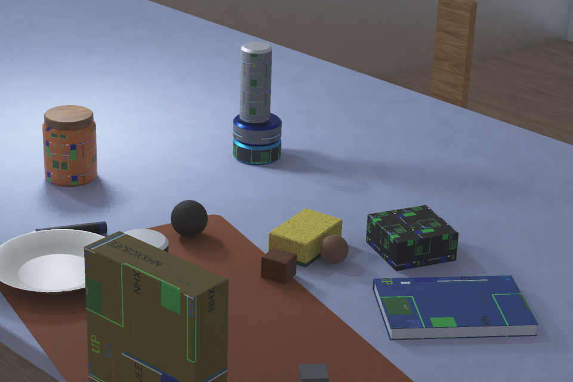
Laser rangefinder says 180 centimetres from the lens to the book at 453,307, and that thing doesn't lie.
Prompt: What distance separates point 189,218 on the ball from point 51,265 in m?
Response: 0.22 metres.

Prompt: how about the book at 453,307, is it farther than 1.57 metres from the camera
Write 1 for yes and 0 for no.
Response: 1

